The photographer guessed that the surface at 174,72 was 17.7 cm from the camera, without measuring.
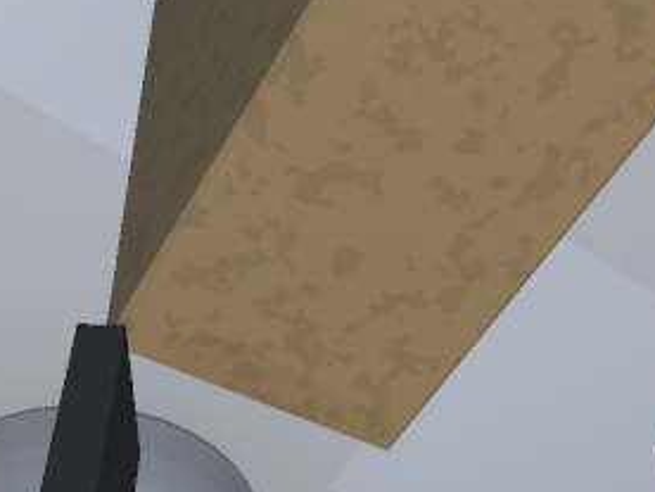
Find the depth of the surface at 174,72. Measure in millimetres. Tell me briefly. It's roughly 163 mm from the lens.
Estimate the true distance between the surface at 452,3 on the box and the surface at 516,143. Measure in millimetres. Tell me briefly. Approximately 17 mm.
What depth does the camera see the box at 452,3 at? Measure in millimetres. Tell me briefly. About 114 mm.
